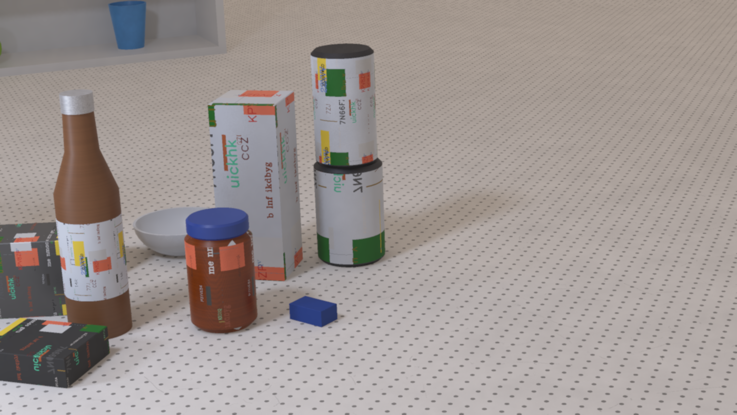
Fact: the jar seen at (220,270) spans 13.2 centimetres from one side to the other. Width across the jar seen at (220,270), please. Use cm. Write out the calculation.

Actual size = 13.2 cm (from the question)
There's nothing to calculate: the width is 13.2 cm.
